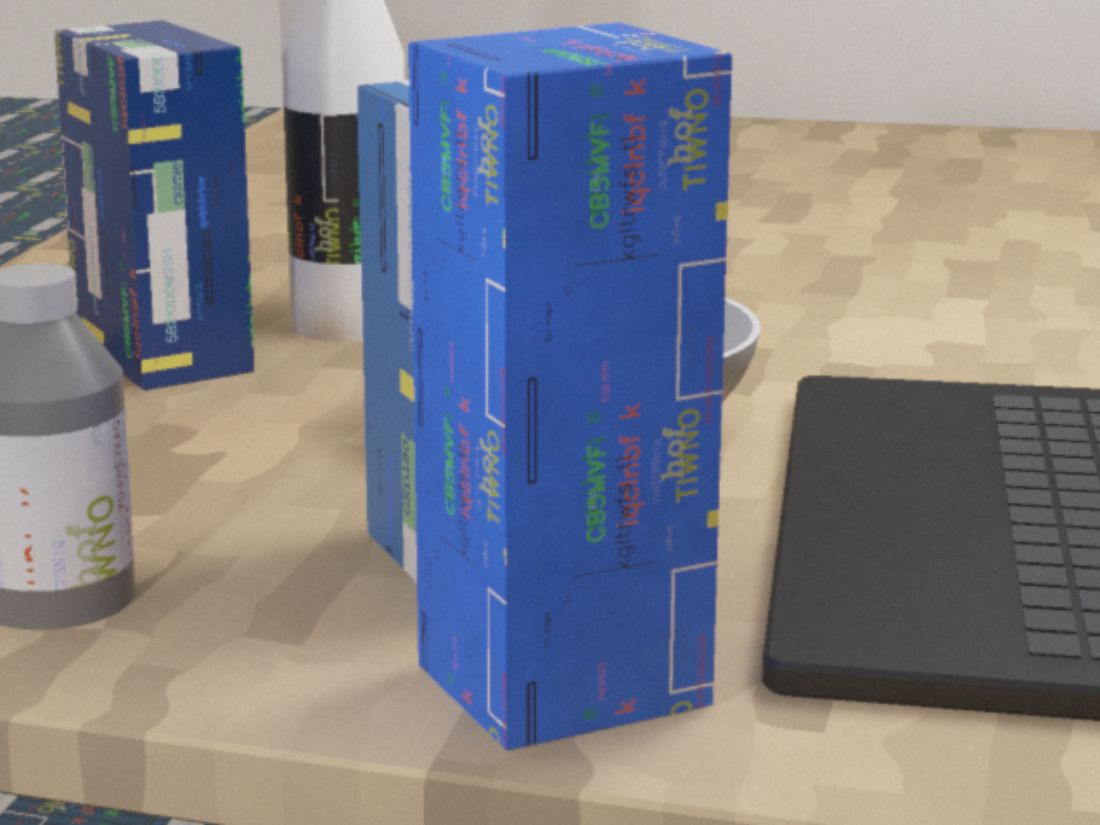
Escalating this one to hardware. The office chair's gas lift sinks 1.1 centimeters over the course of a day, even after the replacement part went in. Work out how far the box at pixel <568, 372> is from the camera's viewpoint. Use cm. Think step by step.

Physical size ≈ 9.6 cm
Edges: (413, 388), (721, 383)
Apparent size = √((721 - 413)² + (388 - 383)²) = 308 px
Focal length ≈ 2180 px
Depth = focal length · physical size / apparent size = 2180 · 9.6 / 308 = 67.9 cm
